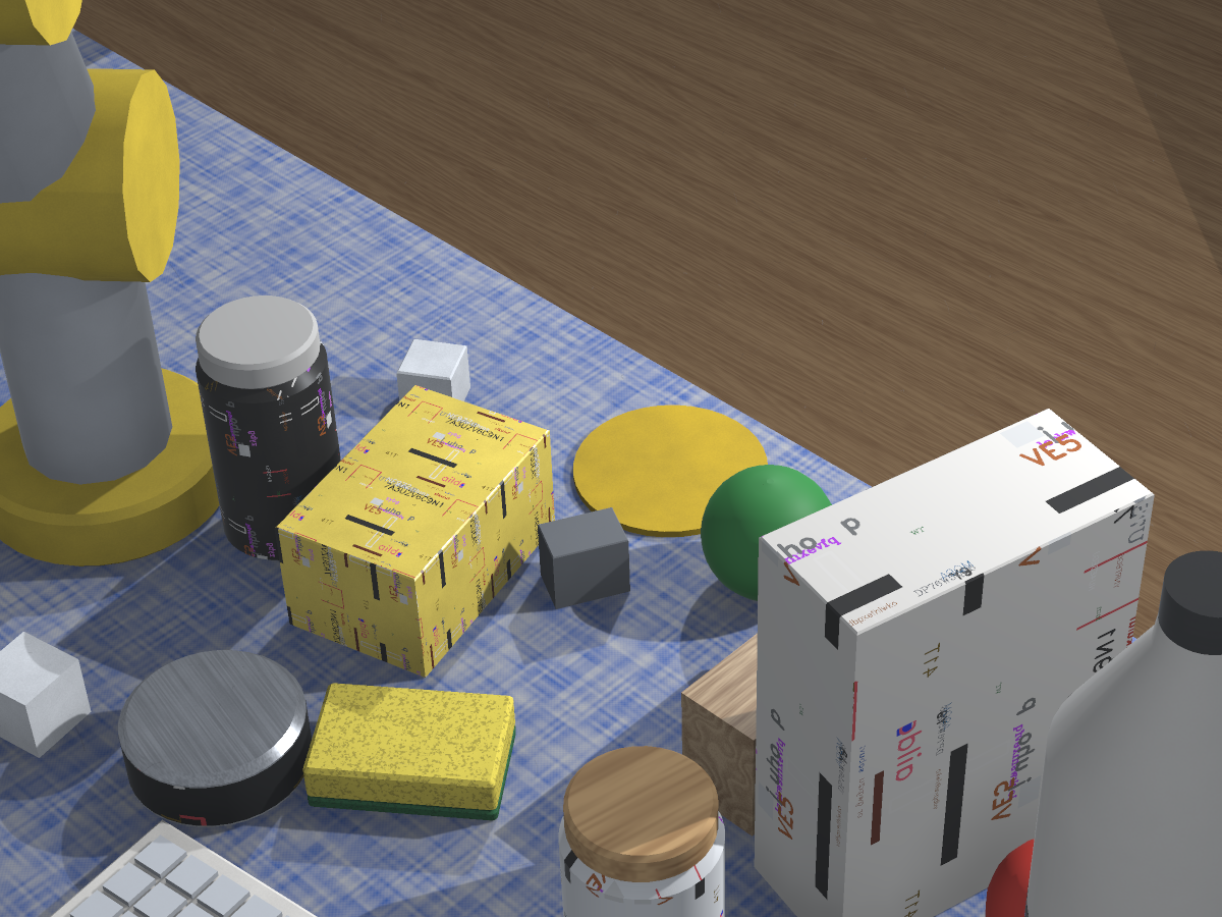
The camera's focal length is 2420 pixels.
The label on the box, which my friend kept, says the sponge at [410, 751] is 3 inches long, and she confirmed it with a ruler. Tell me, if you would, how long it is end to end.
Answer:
3 inches
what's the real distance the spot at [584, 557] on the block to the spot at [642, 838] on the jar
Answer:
9.4 inches
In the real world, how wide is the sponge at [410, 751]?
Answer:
2 inches
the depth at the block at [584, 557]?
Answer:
39.1 inches
